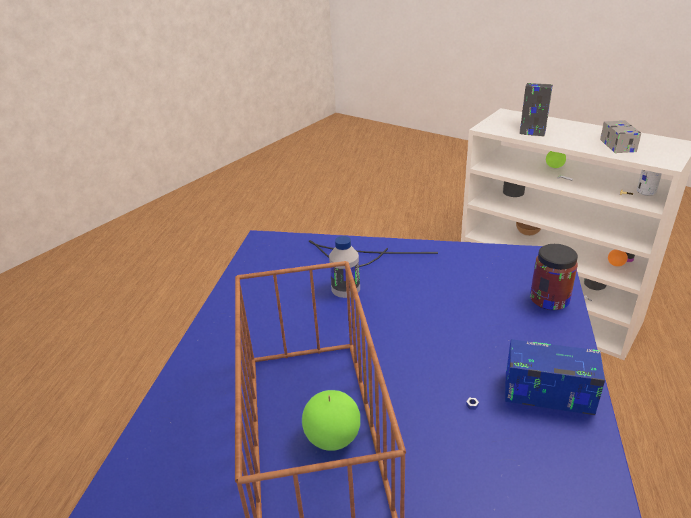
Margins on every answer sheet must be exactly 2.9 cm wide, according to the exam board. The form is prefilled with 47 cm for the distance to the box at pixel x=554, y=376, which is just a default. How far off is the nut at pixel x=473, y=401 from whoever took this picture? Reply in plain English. Seen from the camera, the nut at pixel x=473, y=401 lies at a depth of 87.5 cm.
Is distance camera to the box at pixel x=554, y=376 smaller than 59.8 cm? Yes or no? No.
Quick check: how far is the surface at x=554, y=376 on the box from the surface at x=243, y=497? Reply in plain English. Straight-line distance, the surface at x=554, y=376 on the box to the surface at x=243, y=497: 47.9 cm.
